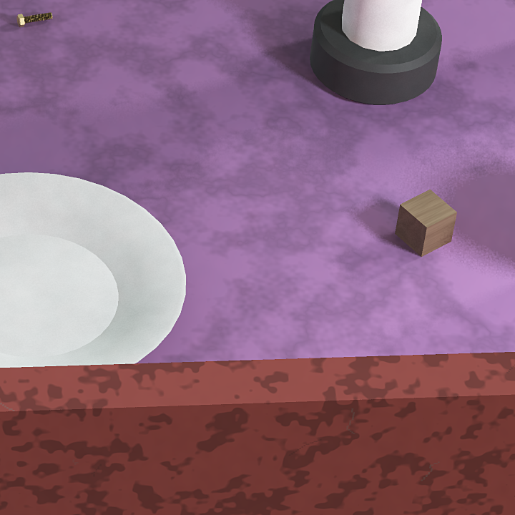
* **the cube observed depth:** 1.51m.
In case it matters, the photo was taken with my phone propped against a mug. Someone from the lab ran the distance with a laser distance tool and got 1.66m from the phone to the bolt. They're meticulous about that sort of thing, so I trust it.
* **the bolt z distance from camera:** 1.66m.
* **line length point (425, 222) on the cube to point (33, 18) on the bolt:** 0.32m.
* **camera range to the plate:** 1.48m.
